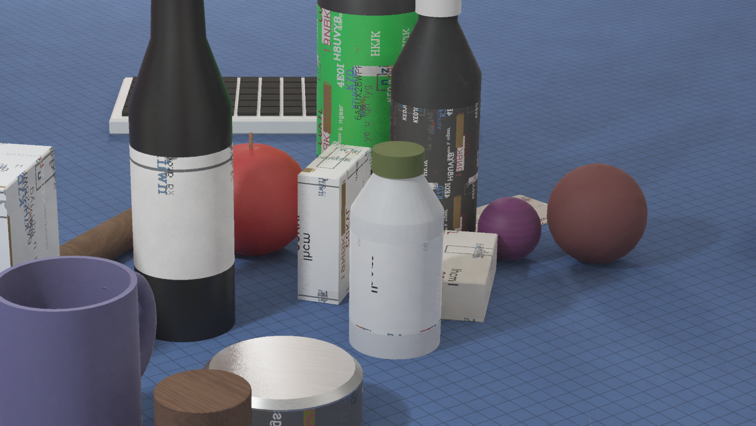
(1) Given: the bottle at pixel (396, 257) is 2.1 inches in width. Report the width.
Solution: 2.1 inches.
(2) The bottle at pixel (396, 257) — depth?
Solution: About 36.7 inches.
